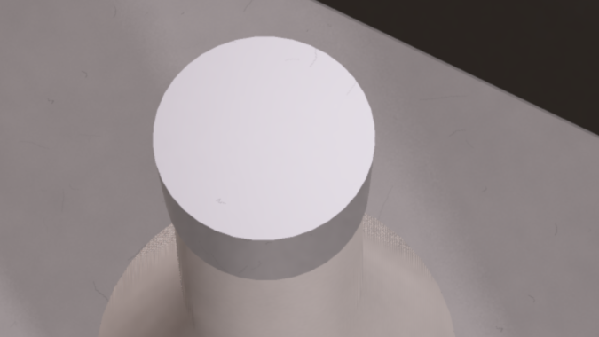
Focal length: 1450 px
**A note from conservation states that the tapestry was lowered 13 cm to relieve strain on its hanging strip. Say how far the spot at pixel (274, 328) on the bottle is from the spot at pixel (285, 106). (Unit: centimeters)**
4.5 cm.

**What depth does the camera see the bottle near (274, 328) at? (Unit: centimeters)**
22.8 cm.

